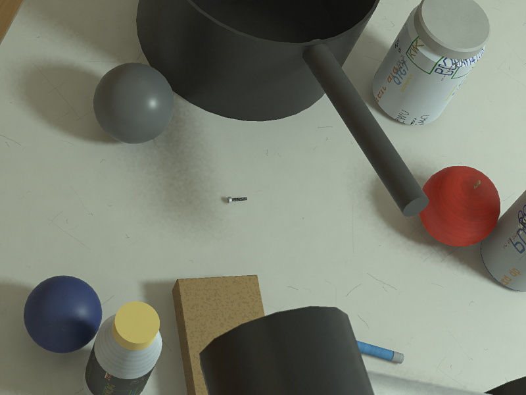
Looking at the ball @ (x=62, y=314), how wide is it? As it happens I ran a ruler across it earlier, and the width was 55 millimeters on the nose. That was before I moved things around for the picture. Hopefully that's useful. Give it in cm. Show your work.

Actual size ≈ 5.5 cm, as given
No estimate is needed, so the answer is 5.5 cm.
